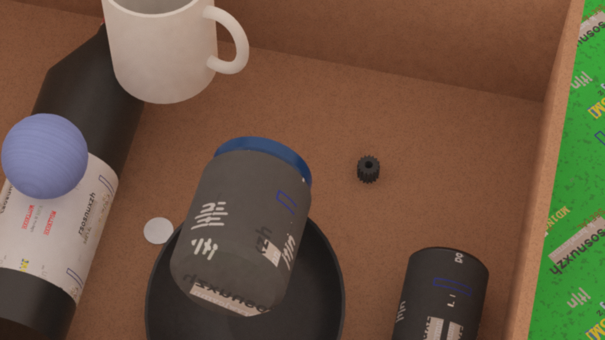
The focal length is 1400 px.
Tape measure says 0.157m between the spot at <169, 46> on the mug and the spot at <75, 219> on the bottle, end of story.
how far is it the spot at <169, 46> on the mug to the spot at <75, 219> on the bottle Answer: It comes to 0.157m.
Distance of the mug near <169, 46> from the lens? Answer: That's 1.096m.
